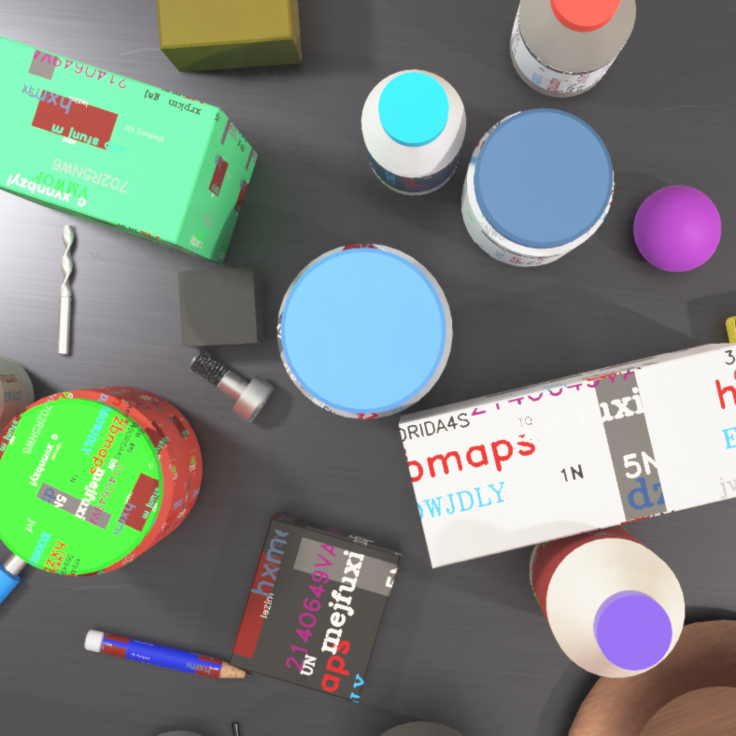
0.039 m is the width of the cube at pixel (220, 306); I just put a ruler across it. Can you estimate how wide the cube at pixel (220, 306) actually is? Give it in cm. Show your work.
Real span: about 3.9 cm (given)
So the width is 3.9 cm.
